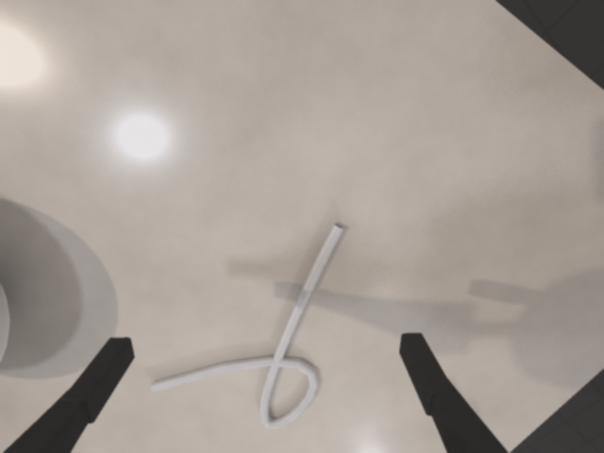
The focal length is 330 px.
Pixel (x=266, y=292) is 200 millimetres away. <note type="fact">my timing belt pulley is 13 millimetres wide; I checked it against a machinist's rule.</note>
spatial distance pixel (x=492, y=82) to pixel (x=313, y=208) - 109 millimetres
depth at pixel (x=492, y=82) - 163 millimetres
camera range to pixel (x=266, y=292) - 200 millimetres
